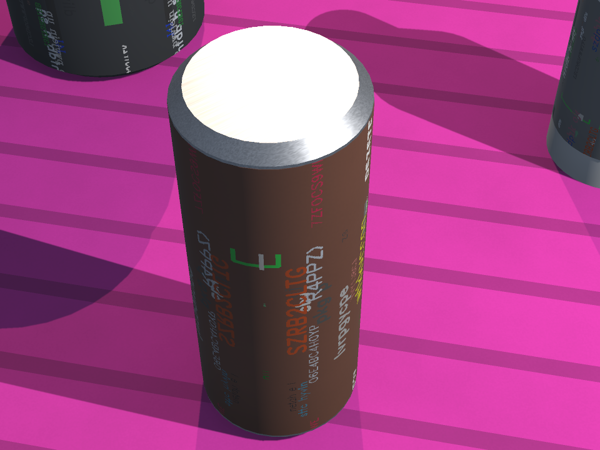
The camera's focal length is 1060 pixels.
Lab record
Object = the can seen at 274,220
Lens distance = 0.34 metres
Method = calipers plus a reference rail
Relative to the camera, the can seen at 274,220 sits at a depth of 0.34 metres.
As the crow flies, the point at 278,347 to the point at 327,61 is 0.11 metres.
